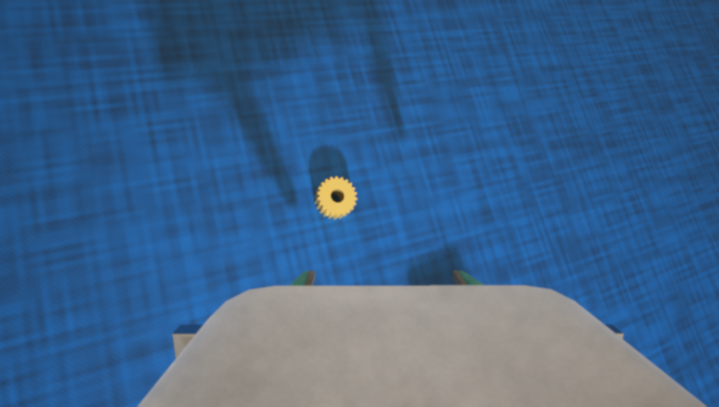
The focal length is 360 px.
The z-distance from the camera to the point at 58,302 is 14.9 centimetres.
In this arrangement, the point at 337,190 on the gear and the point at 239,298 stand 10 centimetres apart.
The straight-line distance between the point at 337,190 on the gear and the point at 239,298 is 10 centimetres.
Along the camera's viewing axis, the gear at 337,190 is 18.3 centimetres out.
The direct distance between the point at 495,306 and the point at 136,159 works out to 16.5 centimetres.
